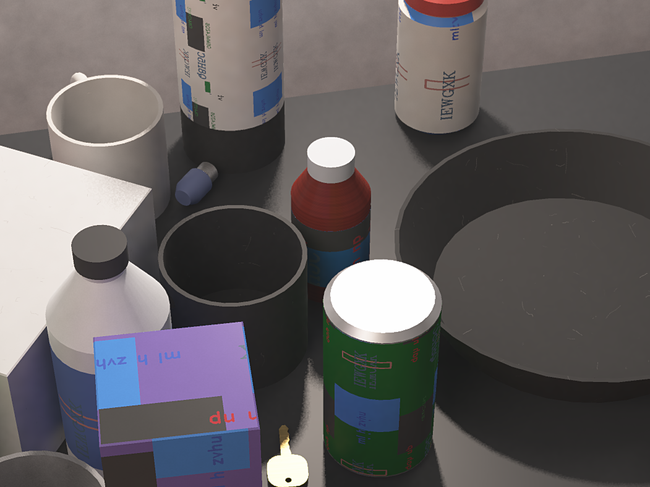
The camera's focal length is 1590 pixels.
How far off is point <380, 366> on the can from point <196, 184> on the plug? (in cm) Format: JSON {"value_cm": 28.9}
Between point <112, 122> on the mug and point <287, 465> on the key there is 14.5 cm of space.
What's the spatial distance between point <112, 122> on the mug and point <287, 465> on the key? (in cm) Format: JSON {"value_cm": 14.5}
